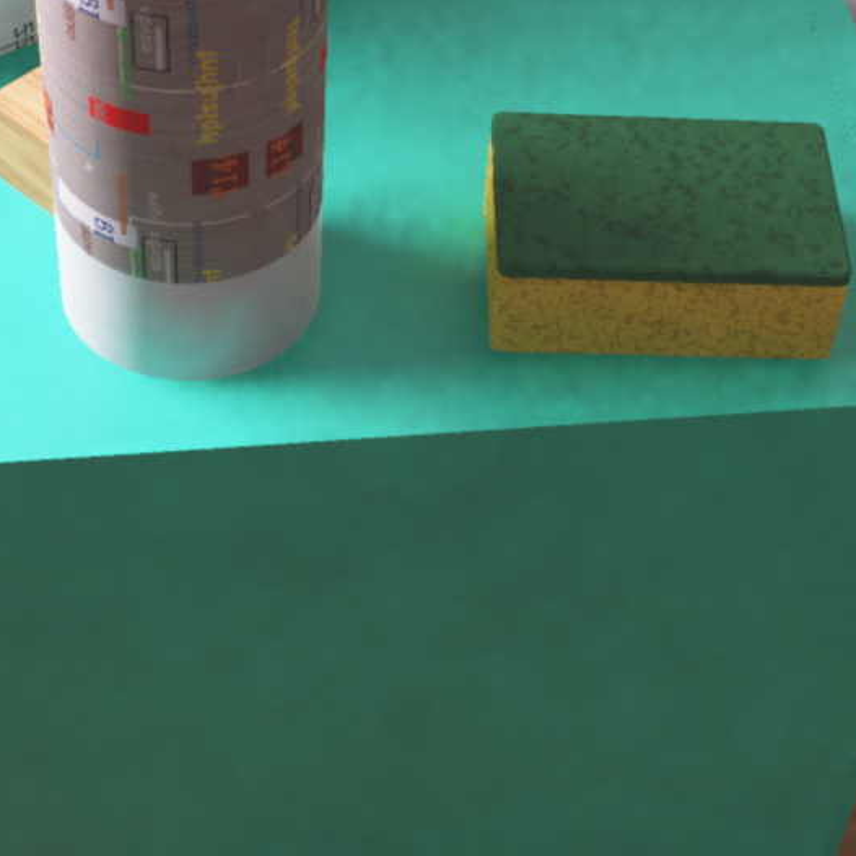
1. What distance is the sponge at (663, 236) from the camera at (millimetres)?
660 millimeters.
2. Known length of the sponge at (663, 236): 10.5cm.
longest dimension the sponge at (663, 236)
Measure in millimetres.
105 millimeters.
